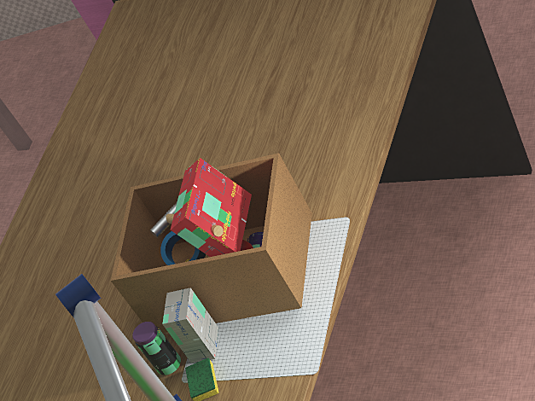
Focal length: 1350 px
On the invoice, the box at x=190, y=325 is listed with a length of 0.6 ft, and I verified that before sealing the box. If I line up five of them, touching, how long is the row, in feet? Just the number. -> 3
